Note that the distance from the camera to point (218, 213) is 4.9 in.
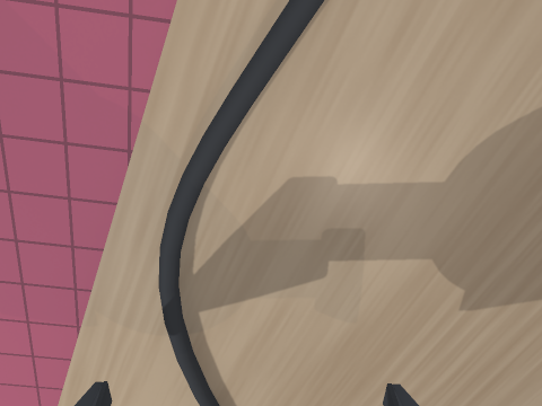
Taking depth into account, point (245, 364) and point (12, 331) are 3.1 in apart.
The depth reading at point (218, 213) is 4.9 in.
